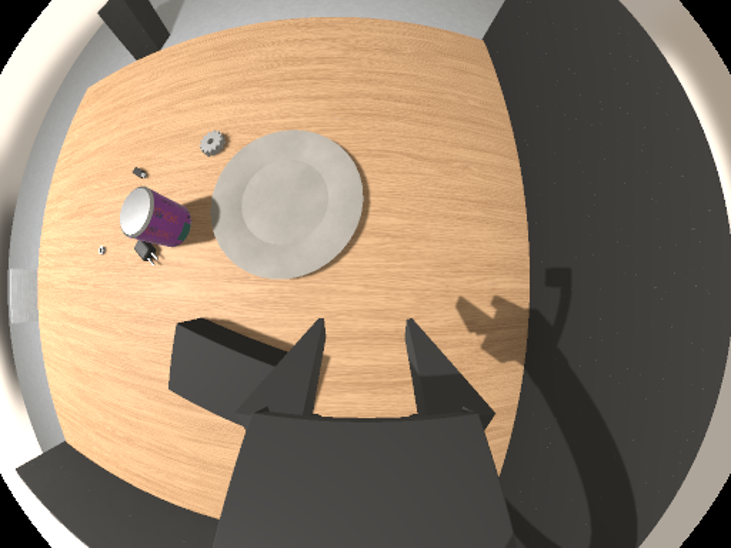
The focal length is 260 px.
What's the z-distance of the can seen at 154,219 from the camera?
approximately 26.1 cm
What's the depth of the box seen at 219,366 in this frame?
approximately 28.3 cm
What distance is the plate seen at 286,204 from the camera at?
approximately 36.9 cm
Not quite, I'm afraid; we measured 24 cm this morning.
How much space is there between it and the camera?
24 cm
